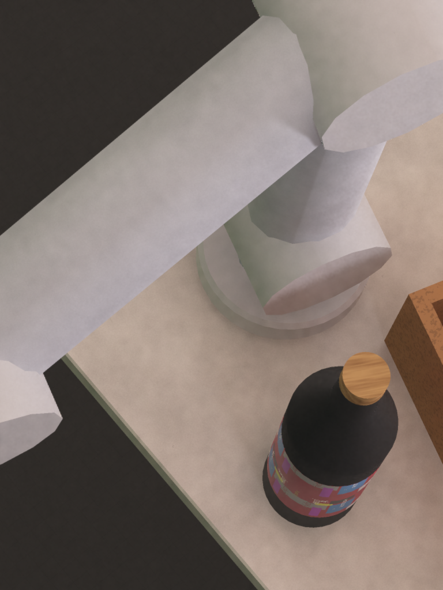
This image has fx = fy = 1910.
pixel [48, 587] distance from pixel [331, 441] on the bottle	46.3 in
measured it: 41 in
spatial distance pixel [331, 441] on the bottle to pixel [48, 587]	41 in
